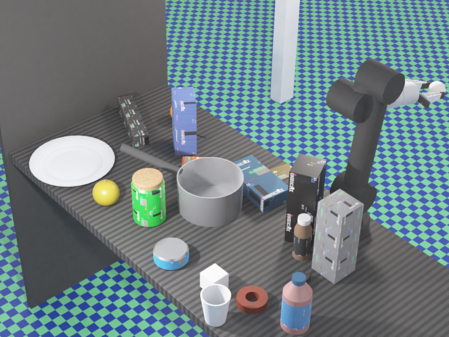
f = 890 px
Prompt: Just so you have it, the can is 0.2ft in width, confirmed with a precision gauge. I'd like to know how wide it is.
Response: The answer is 0.2ft.

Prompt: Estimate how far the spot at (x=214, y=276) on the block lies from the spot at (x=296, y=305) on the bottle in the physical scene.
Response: 0.5ft

